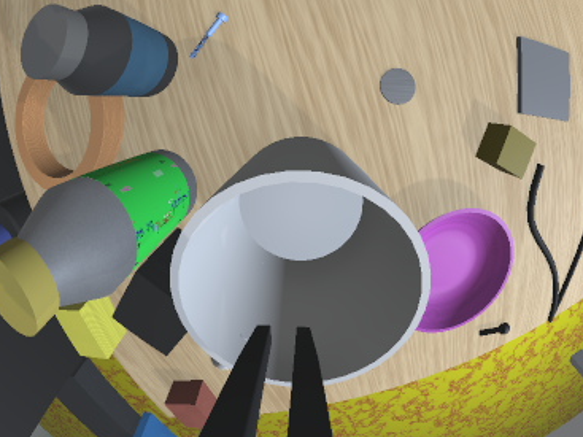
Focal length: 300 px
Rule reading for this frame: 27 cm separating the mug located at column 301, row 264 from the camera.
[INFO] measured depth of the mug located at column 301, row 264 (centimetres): 27
